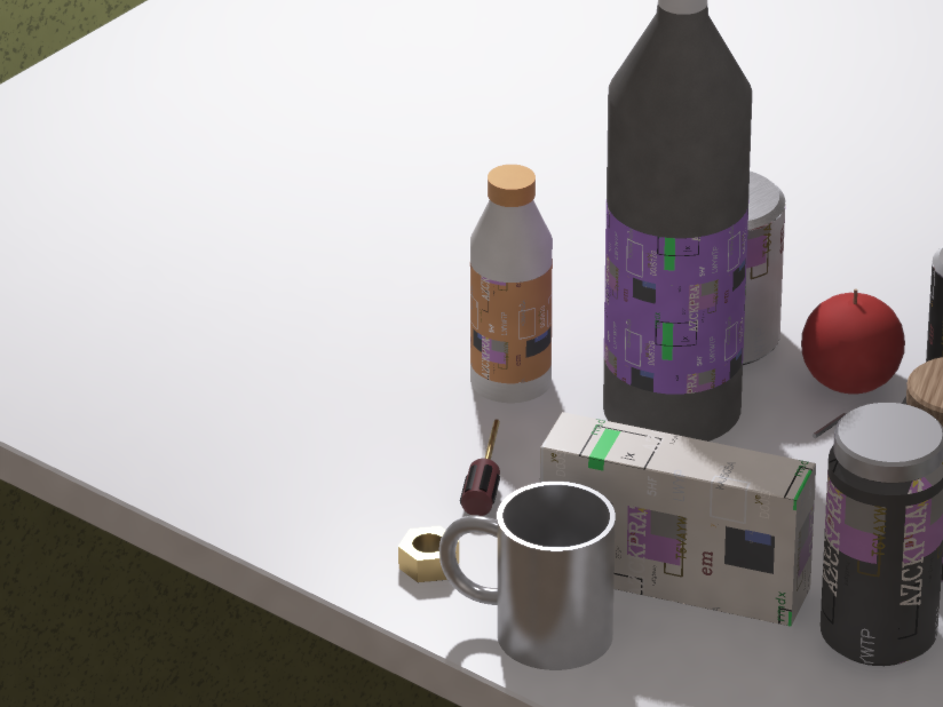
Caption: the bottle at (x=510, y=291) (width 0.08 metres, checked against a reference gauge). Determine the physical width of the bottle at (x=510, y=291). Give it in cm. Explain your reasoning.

True span = 8.0 cm (from the question)
Answer: 8.0 cm
